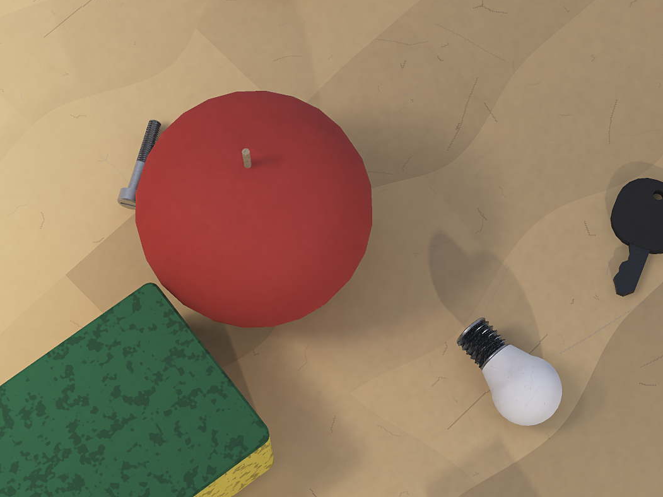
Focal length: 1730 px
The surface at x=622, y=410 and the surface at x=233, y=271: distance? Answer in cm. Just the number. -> 15
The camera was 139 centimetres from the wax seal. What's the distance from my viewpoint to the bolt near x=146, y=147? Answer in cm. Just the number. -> 65
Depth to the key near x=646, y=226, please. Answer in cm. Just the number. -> 64
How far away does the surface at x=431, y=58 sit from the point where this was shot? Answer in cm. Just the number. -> 67
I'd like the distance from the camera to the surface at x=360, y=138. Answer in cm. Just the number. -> 66
